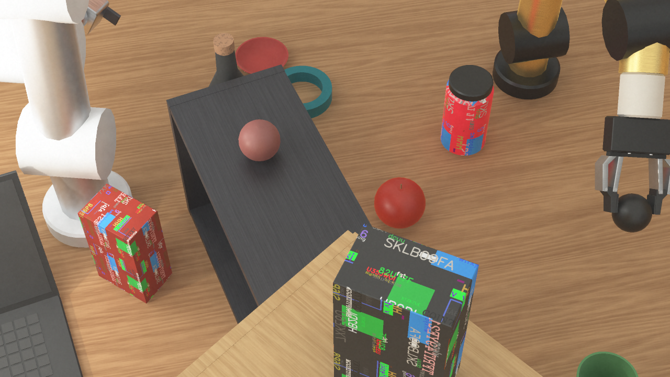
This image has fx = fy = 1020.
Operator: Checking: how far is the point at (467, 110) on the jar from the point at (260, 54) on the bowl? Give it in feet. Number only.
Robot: 1.5
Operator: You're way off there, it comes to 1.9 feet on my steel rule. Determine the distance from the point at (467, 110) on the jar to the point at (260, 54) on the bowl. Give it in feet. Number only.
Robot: 1.9
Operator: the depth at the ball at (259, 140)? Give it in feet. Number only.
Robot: 5.8
